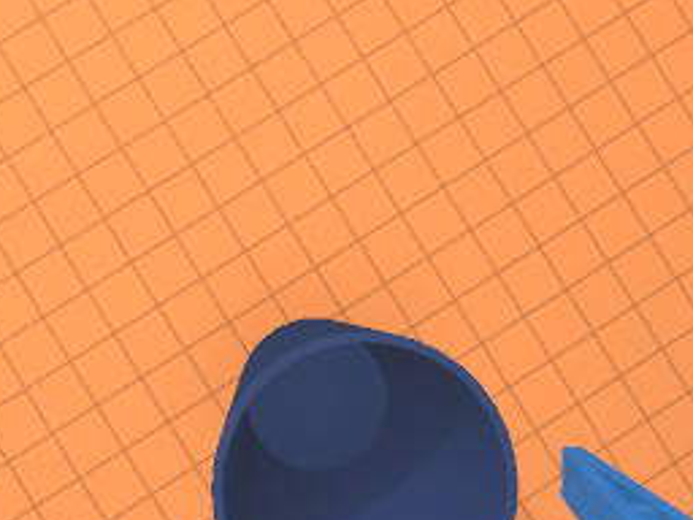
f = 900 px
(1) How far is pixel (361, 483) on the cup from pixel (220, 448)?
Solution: About 10.1 cm.
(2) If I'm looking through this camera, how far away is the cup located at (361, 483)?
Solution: About 34.5 cm.
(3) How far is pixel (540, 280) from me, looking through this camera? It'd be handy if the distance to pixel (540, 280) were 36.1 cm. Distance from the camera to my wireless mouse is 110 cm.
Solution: About 37.2 cm.
